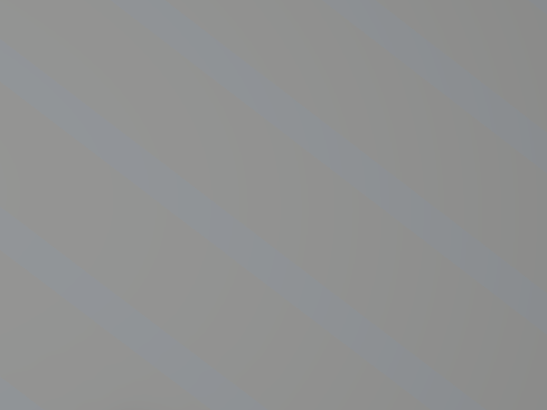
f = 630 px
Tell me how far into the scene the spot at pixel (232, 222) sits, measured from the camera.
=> Roughly 210 millimetres.
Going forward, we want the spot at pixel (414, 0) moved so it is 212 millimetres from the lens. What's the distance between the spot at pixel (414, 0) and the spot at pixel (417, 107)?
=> Roughly 37 millimetres.
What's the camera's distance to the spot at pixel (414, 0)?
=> Roughly 217 millimetres.
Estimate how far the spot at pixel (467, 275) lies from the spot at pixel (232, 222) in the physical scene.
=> Roughly 81 millimetres.
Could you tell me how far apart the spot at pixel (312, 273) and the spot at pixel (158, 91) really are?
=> Roughly 80 millimetres.
